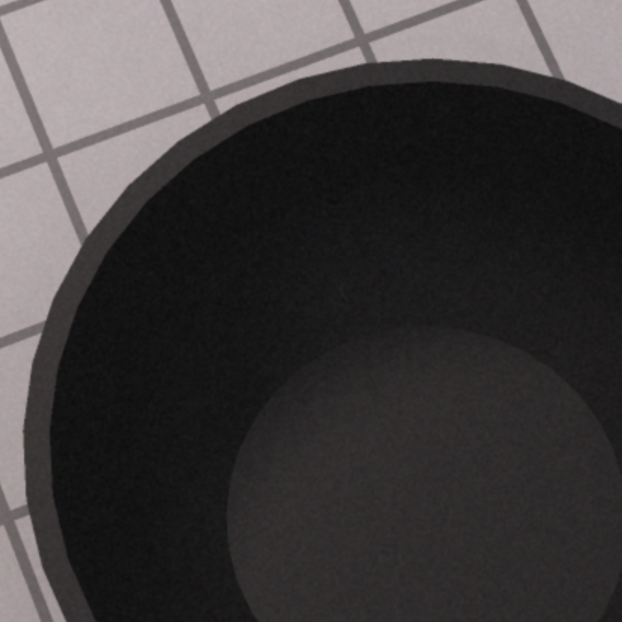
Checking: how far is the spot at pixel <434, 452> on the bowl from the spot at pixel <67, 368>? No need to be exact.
5 centimeters.
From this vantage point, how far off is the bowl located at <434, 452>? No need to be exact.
39 centimeters.
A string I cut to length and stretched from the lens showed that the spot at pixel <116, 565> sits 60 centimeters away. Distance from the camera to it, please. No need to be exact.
60 centimeters.
